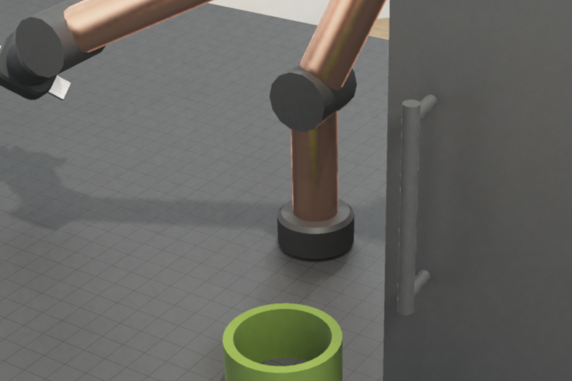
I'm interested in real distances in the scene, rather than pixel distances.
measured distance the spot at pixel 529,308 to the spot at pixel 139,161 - 63 centimetres
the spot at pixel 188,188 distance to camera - 121.2 centimetres
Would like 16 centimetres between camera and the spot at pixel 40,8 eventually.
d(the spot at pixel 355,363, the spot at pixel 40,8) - 98.8 centimetres
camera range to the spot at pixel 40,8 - 173.1 centimetres
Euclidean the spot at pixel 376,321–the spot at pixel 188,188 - 30.8 centimetres
